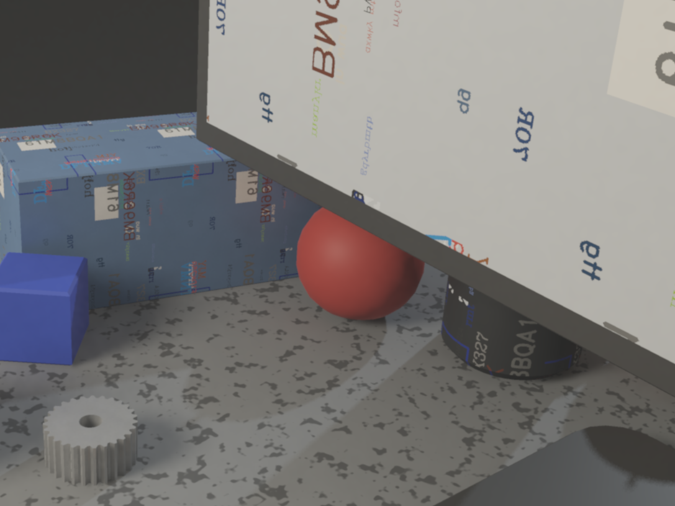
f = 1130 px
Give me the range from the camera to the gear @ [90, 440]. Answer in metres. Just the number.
0.43
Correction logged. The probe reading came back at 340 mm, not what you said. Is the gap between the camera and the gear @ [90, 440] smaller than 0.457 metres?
Yes
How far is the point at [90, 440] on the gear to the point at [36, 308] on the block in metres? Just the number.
0.07
